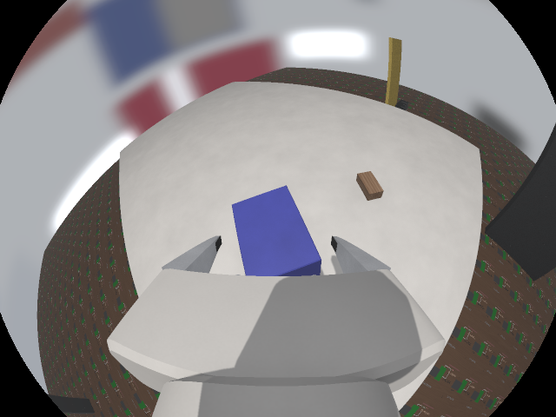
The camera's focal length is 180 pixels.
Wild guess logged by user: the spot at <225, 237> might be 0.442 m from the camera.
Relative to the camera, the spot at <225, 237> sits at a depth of 0.25 m.
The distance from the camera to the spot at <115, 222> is 1.613 m.
